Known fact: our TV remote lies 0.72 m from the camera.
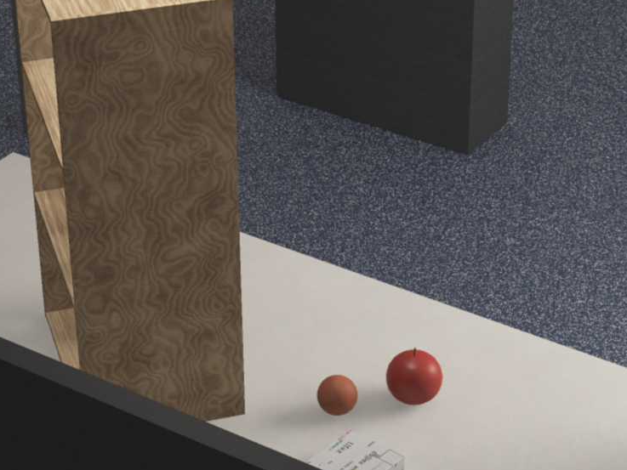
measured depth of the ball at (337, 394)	2.04 m
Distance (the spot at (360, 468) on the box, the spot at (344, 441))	0.05 m
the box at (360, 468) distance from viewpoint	1.95 m
